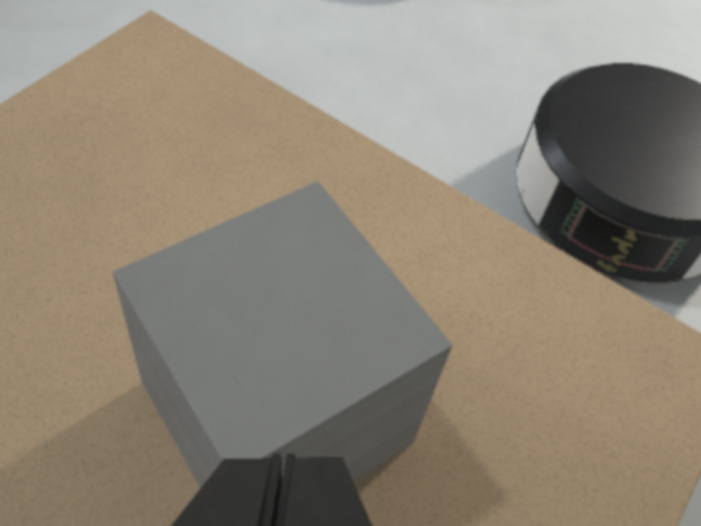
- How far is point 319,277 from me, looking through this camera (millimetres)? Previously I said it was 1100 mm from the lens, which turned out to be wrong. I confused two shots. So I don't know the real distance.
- Along the camera's viewing axis, point 319,277 is 174 mm out.
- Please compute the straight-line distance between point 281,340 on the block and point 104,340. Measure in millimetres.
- In the real scene, point 281,340 on the block and point 104,340 are separated by 79 mm, point to point.
